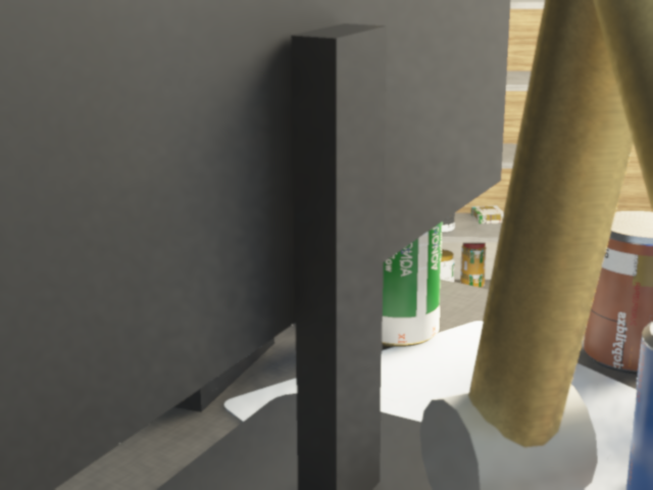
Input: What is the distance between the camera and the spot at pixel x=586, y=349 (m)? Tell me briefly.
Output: Approximately 0.797m.
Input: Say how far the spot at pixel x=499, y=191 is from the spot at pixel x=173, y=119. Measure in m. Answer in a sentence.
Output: That's roughly 3.624m.
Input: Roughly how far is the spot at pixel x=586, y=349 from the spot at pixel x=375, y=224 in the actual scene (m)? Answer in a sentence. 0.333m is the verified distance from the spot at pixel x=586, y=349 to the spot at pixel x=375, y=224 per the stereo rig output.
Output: I get 0.333m.
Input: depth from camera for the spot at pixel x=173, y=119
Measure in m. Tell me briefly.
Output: Depth: 0.436m.
